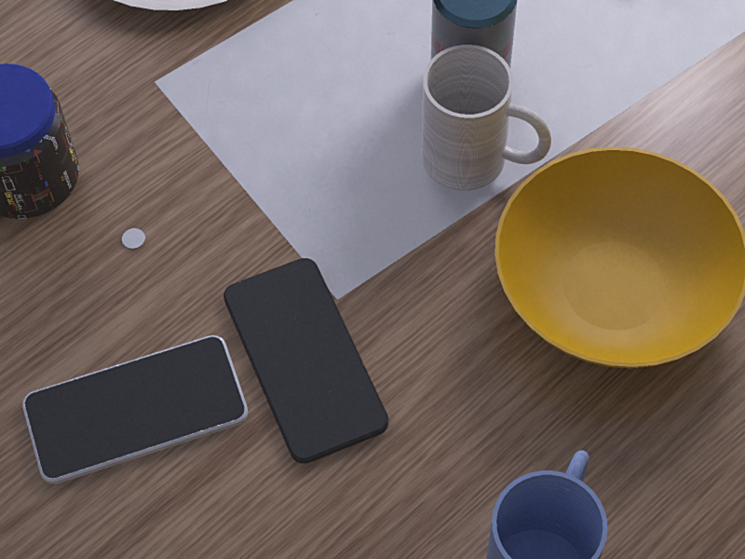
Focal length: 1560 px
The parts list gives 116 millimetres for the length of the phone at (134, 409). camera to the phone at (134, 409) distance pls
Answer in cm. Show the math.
Actual size = 11.6 cm (from the question)
Endpoints: (32, 441), (236, 375)
Size in pixels = √((236 − 32)² + (441 − 375)²) = 214 px
Depth = focal length × actual size / size in pixels = 1560 × 11.6 / 214 = 84.6 cm
